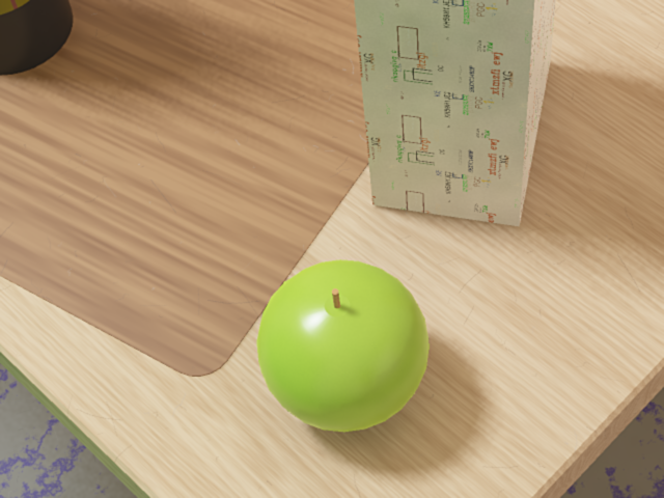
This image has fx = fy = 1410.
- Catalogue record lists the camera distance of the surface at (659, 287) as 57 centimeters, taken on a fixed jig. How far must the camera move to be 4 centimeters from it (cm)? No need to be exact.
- 53 centimeters
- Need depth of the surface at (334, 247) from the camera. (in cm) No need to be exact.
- Approximately 59 centimeters
